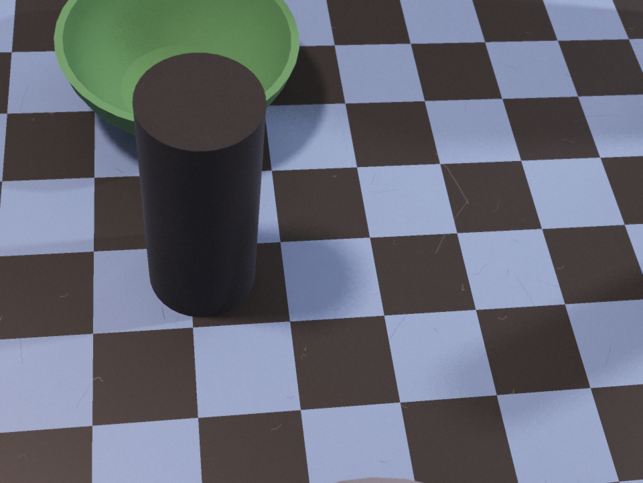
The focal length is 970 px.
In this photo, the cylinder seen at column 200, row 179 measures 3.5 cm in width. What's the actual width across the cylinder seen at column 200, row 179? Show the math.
True size ≈ 3.5 cm (your figure)
No estimate is needed, so the answer is 3.5 cm.
